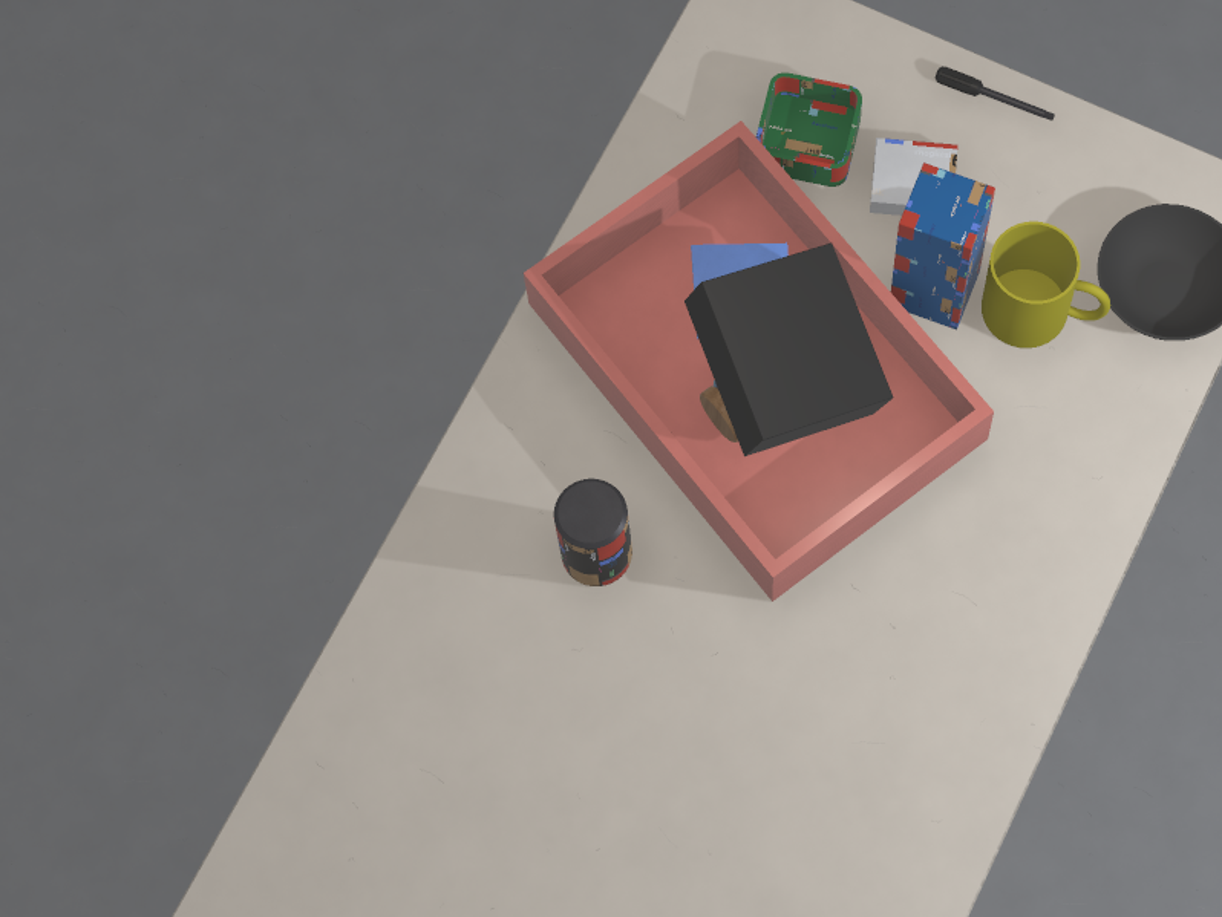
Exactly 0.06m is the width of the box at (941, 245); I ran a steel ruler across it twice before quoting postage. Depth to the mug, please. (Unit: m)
2.09
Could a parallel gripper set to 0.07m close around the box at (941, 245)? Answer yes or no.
Yes
